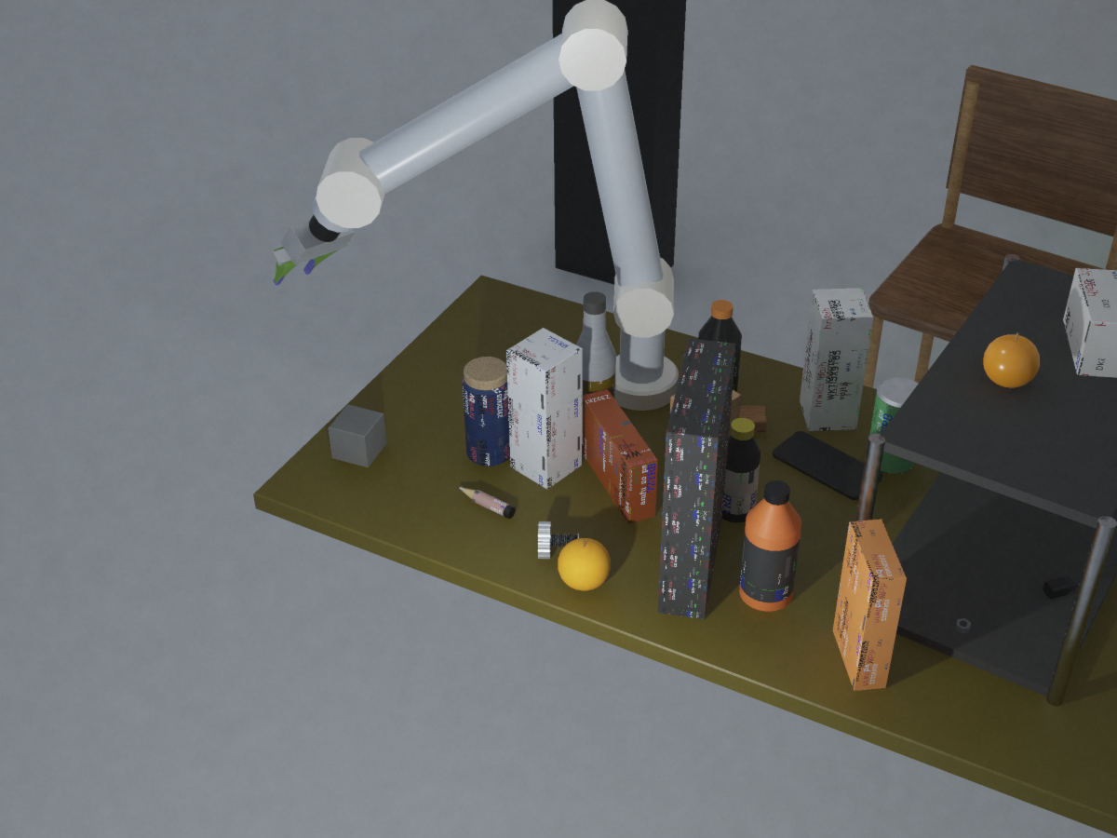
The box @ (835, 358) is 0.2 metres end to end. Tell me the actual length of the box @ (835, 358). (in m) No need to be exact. 0.2 metres
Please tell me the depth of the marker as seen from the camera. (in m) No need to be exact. Approximately 1.9 metres
